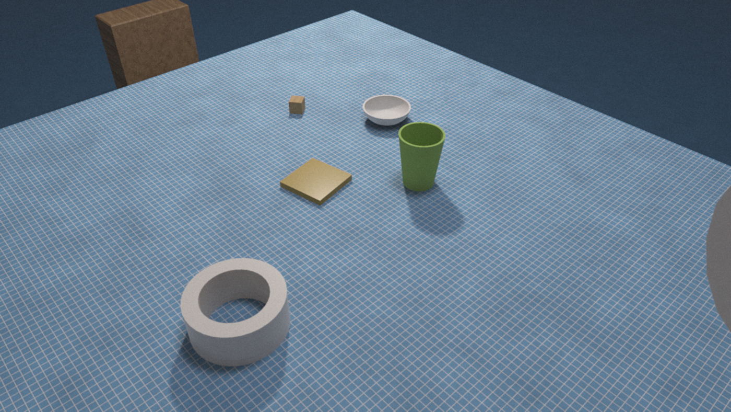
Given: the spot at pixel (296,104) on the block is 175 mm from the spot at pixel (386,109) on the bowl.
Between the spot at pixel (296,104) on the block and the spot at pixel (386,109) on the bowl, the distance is 175 mm.
